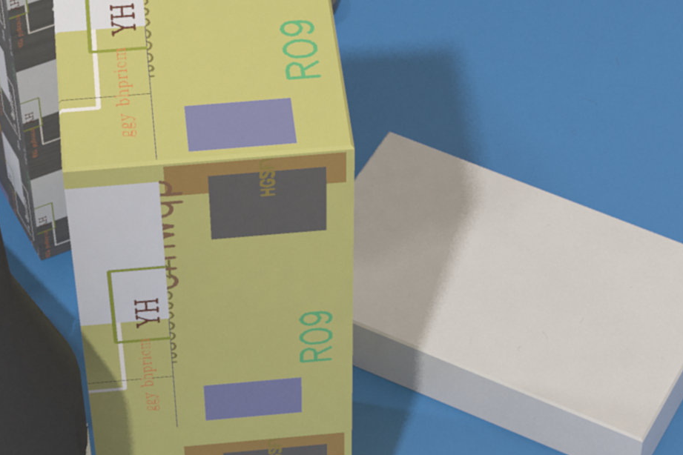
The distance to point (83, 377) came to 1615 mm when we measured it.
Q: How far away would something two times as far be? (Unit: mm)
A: 3230 mm
